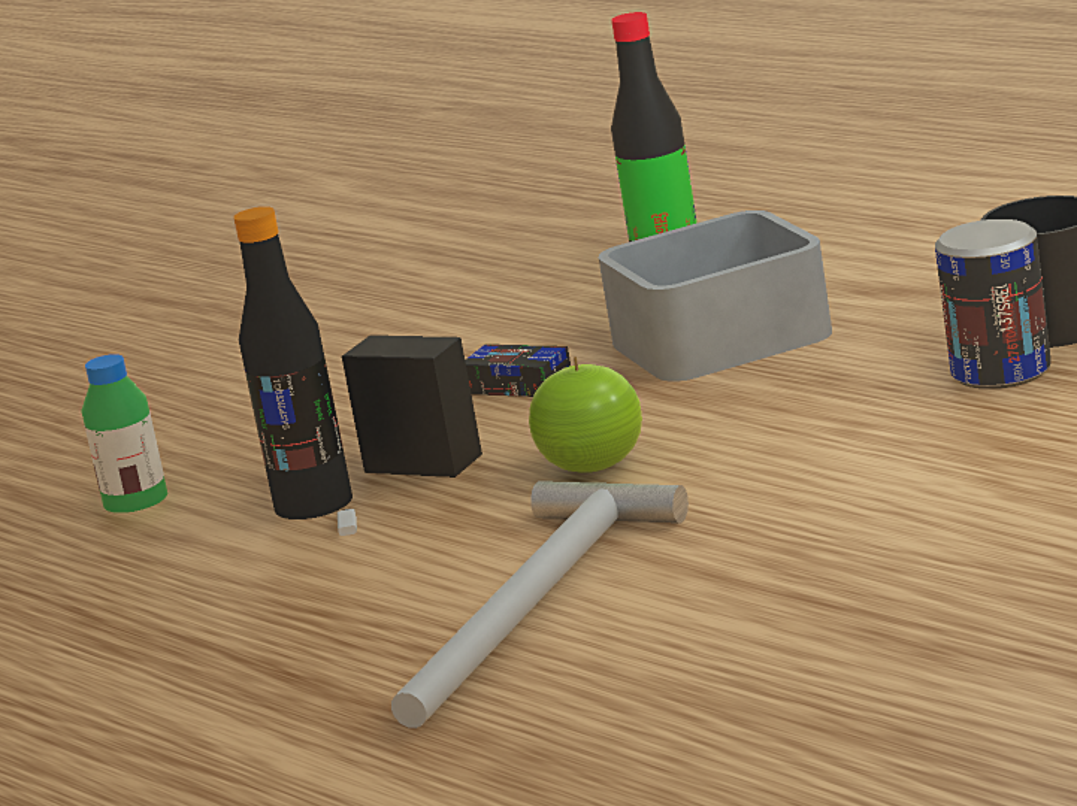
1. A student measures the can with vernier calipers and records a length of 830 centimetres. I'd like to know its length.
Roughly 13 centimetres. The 830 centimetres figure must have the wrong number or unit.
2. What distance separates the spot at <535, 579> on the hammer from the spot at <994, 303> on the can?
Approx. 44 centimetres.
